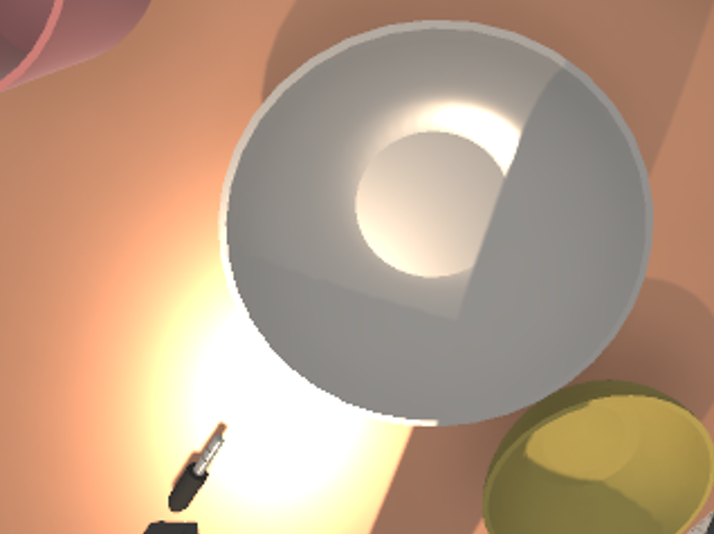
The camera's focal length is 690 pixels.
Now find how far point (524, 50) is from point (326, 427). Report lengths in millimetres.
216 mm
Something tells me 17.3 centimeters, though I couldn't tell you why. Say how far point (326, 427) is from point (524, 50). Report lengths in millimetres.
216 mm
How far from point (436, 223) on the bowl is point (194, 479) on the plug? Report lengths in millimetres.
192 mm
